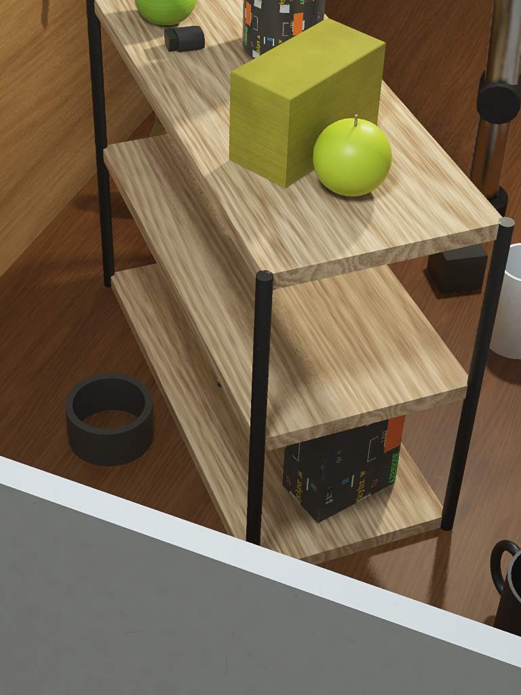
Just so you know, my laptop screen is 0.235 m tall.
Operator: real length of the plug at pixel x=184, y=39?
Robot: ~0.038 m.
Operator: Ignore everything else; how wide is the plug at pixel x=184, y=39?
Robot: ~0.023 m.
